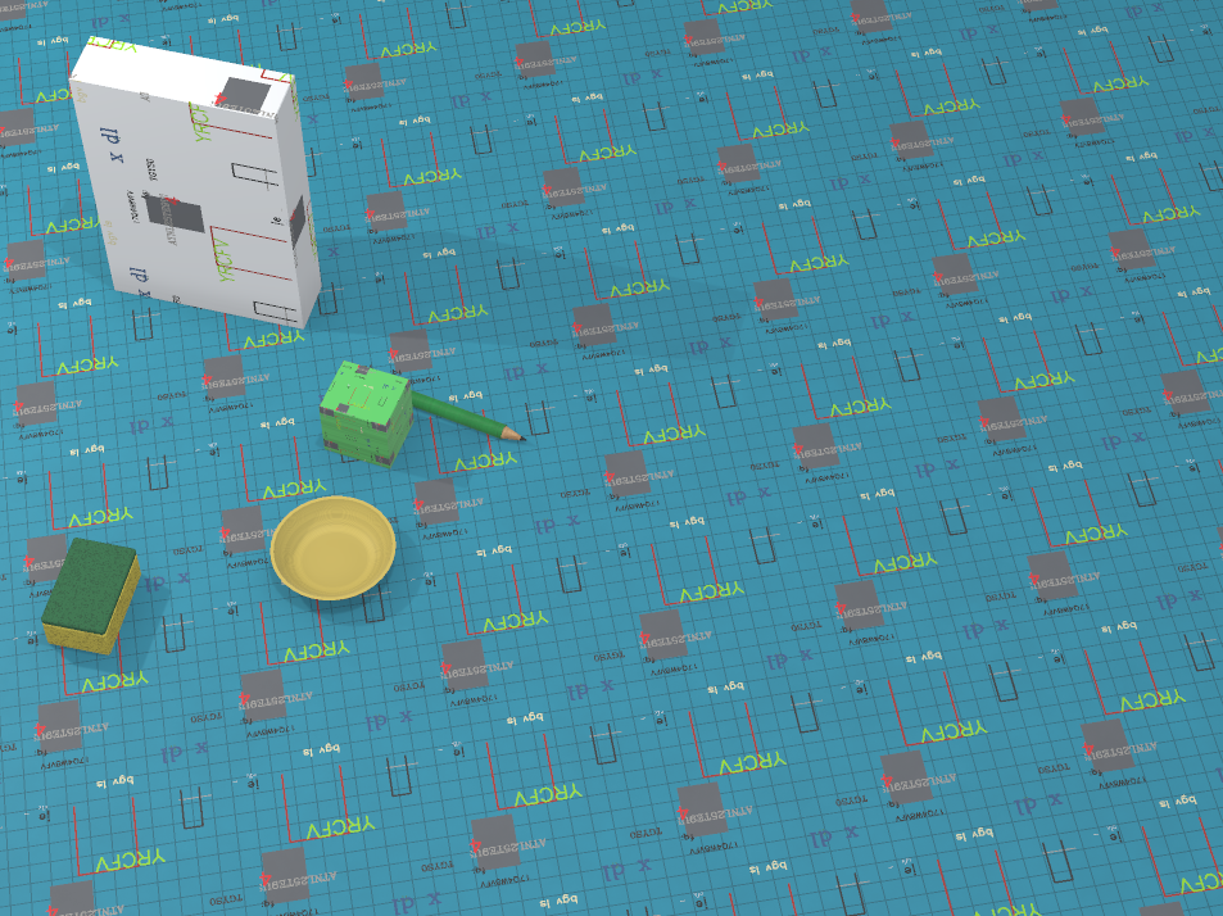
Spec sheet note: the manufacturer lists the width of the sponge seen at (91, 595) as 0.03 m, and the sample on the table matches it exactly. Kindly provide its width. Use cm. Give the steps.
Physical span = 3.0 cm (from the question)
Answer: 3.0 cm
